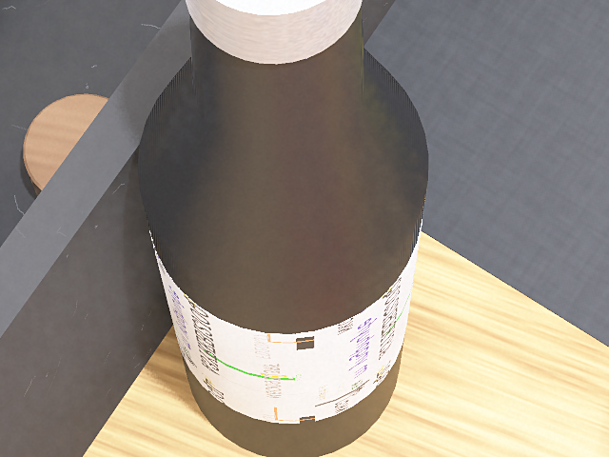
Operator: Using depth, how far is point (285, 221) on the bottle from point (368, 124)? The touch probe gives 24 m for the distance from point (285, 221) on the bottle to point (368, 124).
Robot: It looks closer to 24mm, so I'd double-check that 24 m.
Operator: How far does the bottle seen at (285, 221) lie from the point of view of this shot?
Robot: 335mm.
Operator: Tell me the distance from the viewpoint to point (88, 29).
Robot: 525mm.
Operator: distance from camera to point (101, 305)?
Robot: 422mm.
